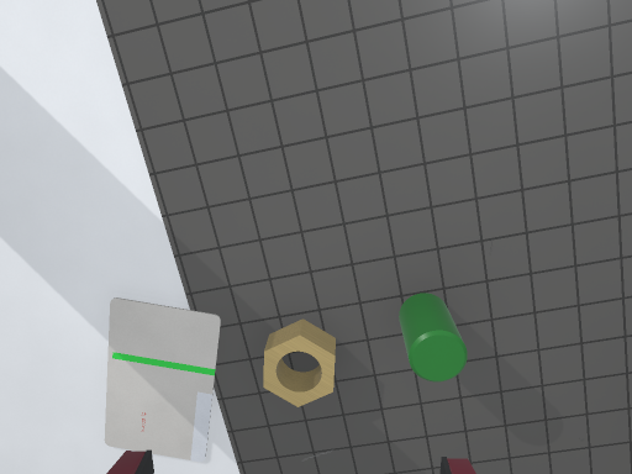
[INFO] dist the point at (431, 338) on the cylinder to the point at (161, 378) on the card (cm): 13.9
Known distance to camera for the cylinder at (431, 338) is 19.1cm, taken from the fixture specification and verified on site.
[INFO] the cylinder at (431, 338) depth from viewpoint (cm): 19.1
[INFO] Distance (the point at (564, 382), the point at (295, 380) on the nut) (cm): 12.9
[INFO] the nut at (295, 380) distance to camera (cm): 23.6
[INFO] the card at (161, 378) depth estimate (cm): 24.8
